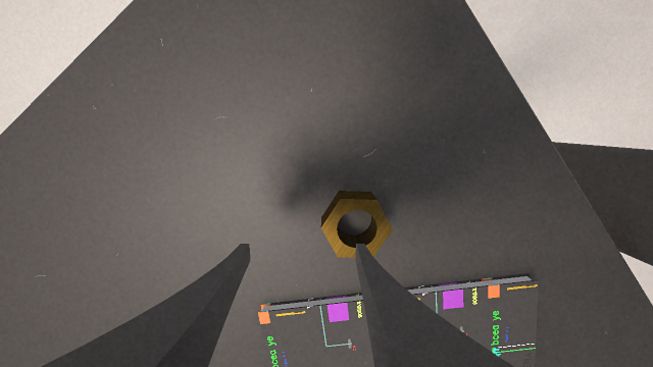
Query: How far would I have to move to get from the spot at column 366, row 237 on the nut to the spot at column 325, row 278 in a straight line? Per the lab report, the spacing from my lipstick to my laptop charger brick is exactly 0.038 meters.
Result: Roughly 0.047 meters
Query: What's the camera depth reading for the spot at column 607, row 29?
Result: Roughly 0.936 meters
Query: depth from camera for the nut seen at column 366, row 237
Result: Roughly 0.181 meters
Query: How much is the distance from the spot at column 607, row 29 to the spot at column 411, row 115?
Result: Roughly 1.28 meters
